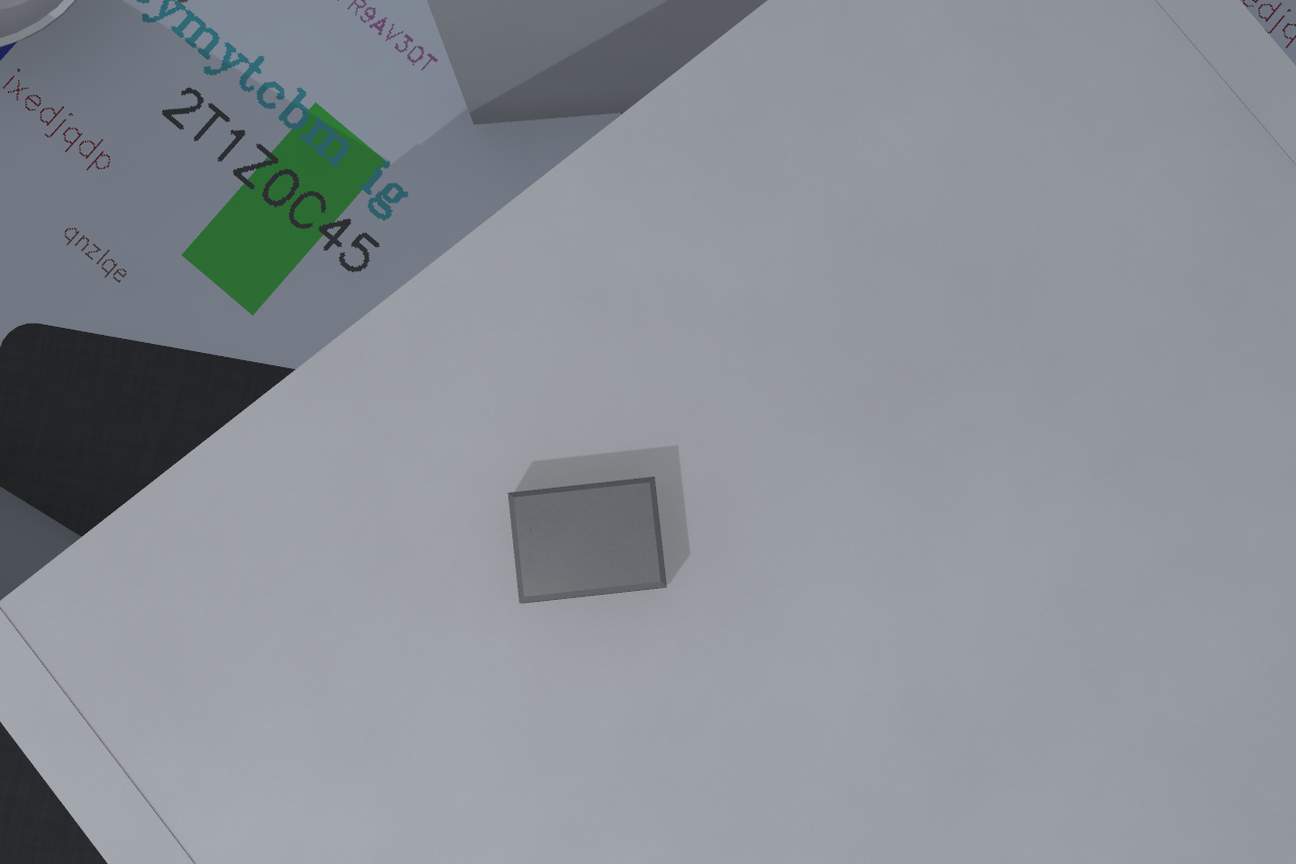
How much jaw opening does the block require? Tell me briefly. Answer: About 3.4 cm across.
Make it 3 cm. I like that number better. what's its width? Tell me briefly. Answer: Just about 3.4 cm.
